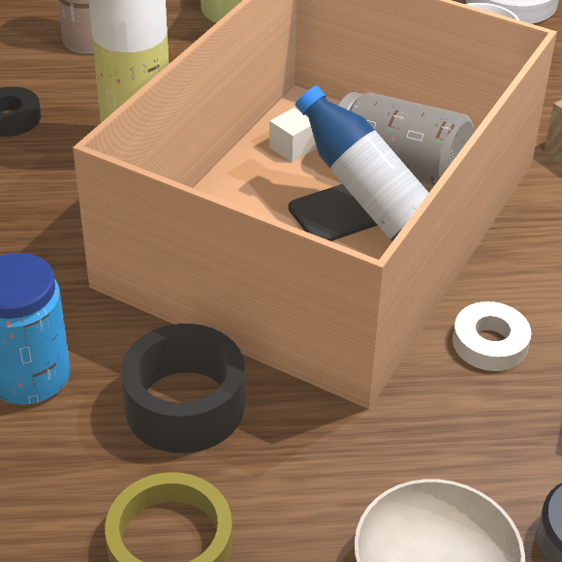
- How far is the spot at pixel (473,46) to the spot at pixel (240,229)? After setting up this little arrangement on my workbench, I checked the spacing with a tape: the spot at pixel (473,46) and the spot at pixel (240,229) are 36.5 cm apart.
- 36.5 cm
